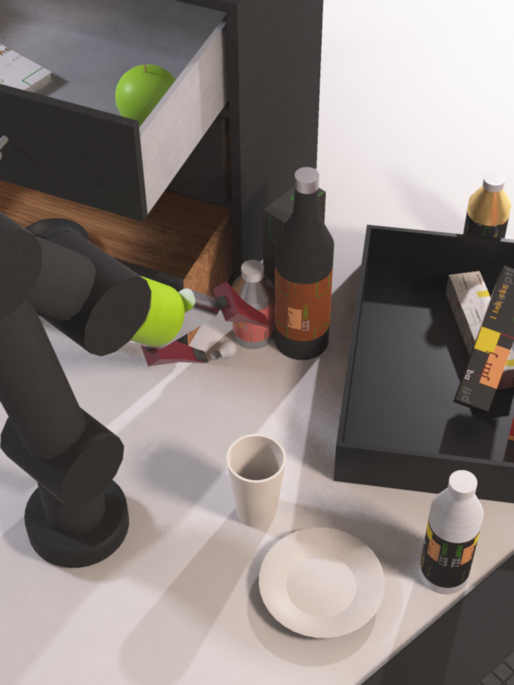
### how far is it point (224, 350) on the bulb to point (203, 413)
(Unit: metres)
about 0.1 m

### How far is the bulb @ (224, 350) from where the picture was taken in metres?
about 1.66 m

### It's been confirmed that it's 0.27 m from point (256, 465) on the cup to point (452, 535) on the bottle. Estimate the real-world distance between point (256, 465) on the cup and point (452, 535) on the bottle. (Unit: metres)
0.27 m

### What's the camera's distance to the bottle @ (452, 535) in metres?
about 1.35 m

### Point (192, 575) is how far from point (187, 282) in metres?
about 0.39 m

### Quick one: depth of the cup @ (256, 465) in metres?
about 1.49 m

